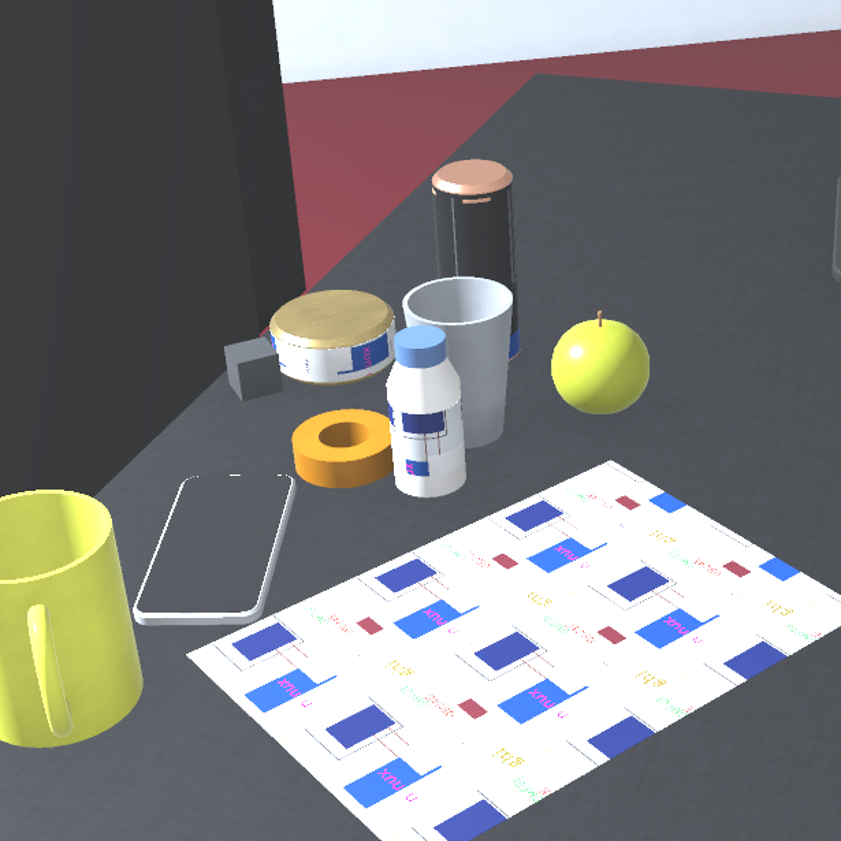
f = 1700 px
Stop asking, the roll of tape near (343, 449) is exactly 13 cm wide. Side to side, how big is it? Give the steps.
True size: about 13.0 cm (as stated)
There's nothing to calculate: the width is 13.0 cm.
